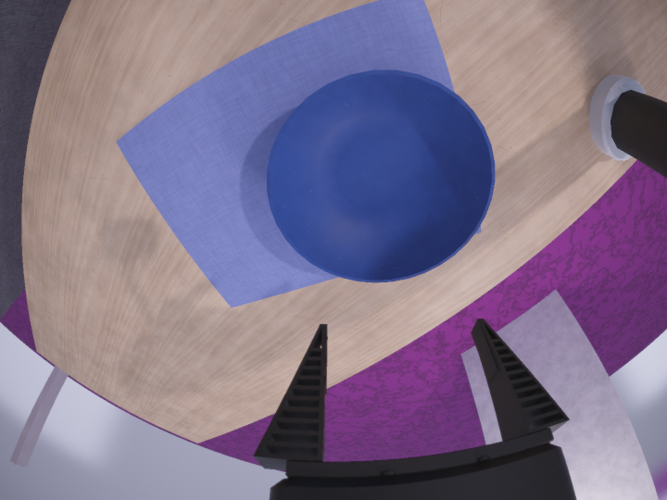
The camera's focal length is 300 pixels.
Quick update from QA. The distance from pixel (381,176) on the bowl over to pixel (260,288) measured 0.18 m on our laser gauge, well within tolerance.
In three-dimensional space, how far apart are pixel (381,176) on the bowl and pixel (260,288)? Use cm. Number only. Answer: 18
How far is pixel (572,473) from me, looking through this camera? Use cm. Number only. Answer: 82.9
